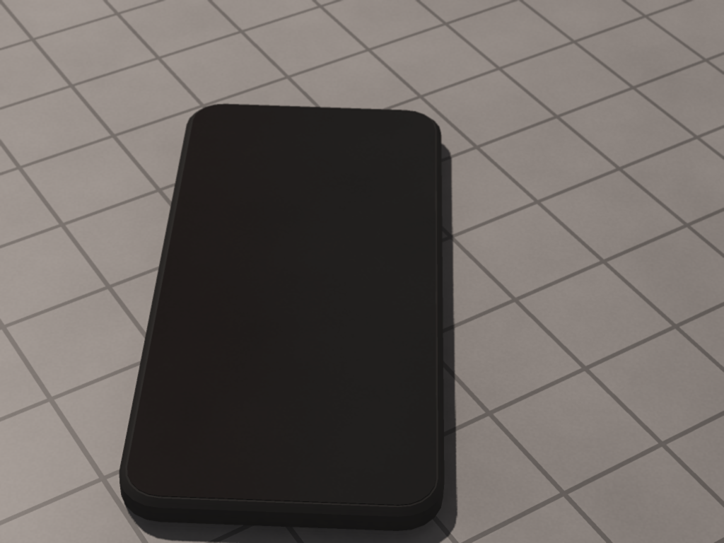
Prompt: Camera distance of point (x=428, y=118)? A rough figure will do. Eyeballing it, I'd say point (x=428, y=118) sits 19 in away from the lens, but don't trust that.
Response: 18 in.

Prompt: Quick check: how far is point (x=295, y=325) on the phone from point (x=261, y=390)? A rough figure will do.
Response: 1 in.

